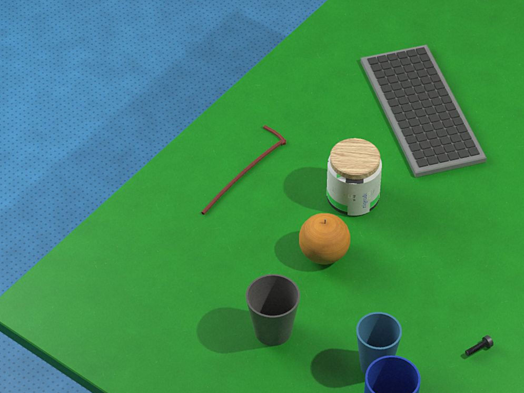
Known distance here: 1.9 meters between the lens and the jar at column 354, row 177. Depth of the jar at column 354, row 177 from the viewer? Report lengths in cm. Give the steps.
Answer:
Distance ≈ 190.0 cm (as stated)
So the depth is 190.0 cm.
